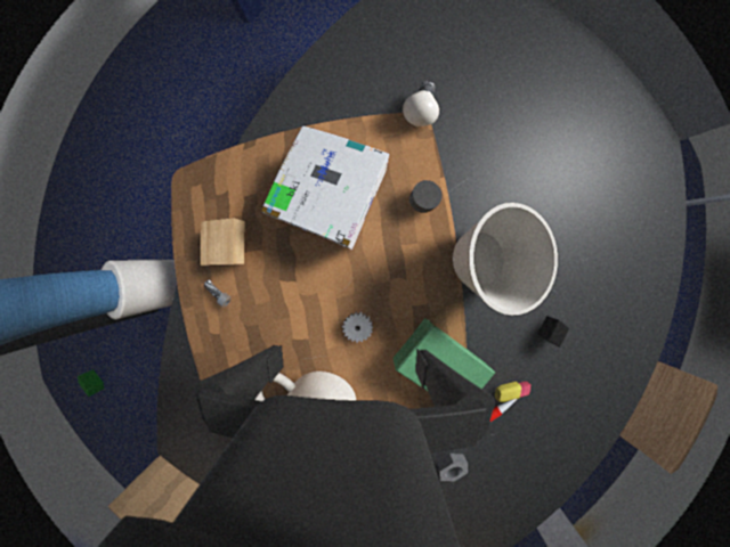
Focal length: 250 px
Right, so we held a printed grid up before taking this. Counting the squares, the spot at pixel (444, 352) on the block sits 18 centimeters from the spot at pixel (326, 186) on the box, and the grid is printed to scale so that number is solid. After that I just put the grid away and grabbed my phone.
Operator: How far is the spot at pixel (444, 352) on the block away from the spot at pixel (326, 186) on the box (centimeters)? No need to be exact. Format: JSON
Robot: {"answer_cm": 18}
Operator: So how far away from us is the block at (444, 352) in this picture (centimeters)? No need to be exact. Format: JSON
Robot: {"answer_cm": 21}
